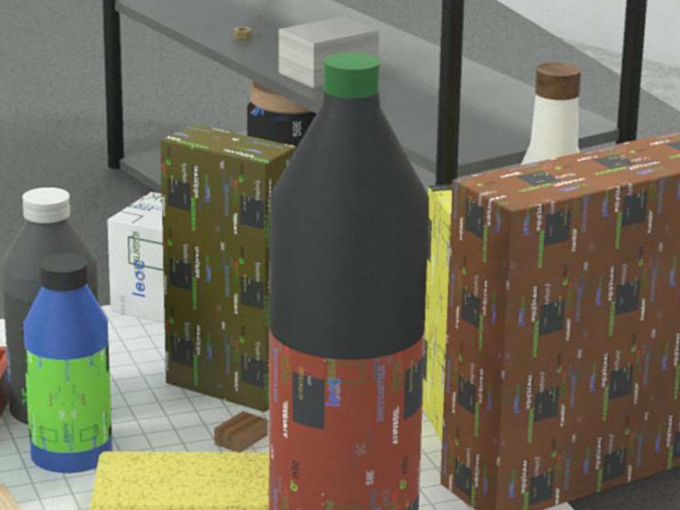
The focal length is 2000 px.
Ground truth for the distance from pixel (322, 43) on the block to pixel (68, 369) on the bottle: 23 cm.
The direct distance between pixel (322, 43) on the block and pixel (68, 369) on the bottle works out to 23 cm.
